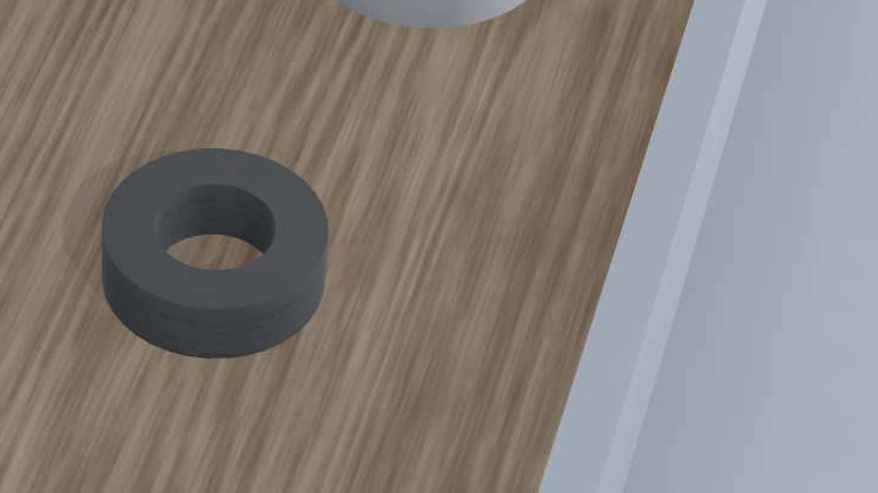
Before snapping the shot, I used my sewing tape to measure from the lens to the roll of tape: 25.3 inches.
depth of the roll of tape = 25.3 inches
